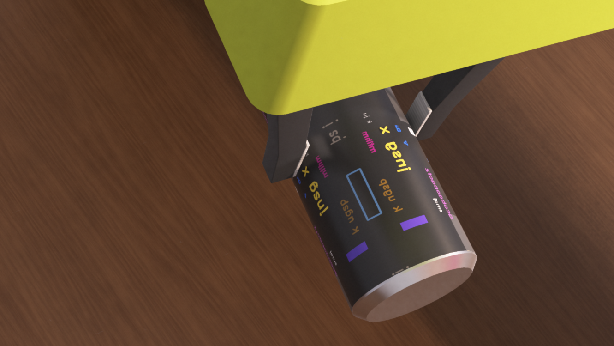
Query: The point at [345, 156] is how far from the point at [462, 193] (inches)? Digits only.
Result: 44.4
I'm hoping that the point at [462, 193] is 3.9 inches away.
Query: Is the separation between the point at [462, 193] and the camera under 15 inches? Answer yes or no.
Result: no
